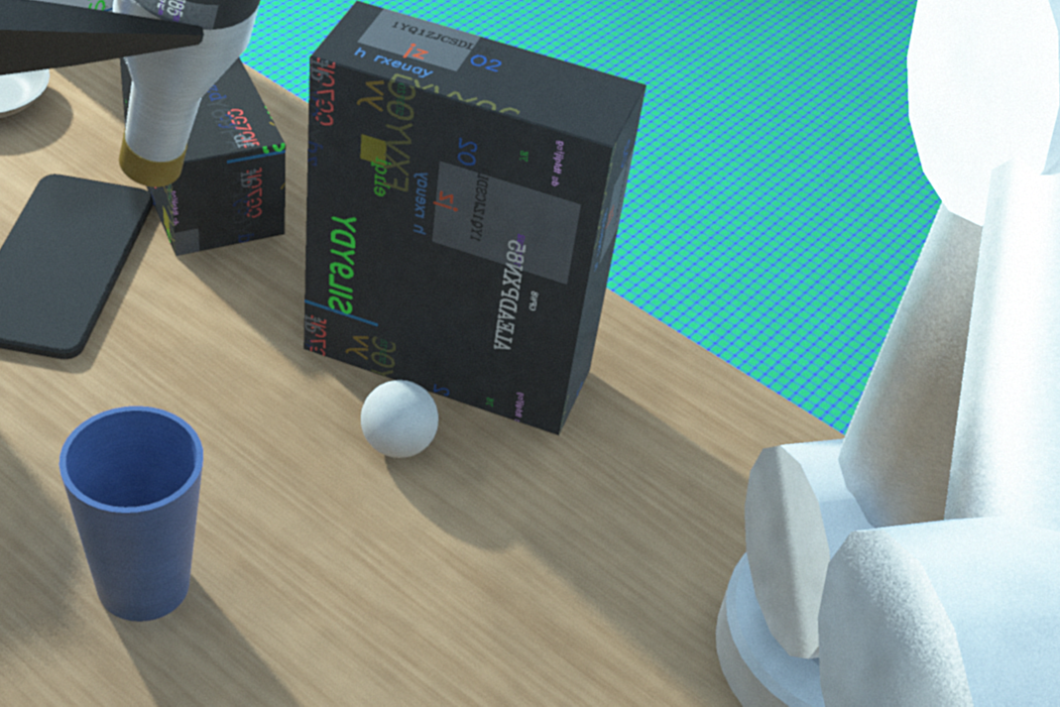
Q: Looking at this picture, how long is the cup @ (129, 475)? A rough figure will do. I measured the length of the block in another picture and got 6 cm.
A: 11 cm
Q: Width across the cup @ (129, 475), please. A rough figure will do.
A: 6 cm
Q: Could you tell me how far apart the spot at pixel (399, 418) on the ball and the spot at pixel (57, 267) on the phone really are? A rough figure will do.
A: 25 cm
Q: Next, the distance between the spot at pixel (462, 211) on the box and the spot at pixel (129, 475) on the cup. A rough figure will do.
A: 22 cm
